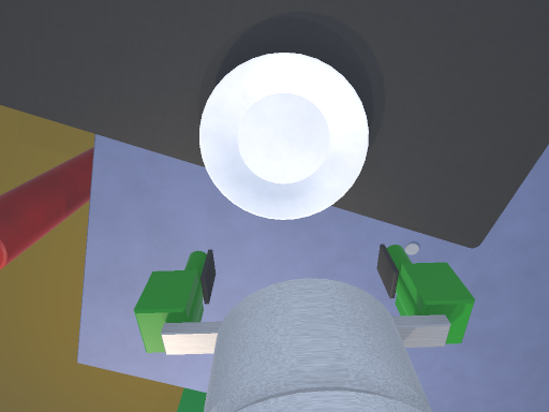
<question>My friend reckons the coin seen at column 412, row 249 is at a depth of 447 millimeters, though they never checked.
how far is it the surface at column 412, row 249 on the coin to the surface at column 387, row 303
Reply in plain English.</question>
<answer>Somewhere around 100 millimeters.</answer>
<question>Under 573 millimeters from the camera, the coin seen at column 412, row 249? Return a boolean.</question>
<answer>True</answer>
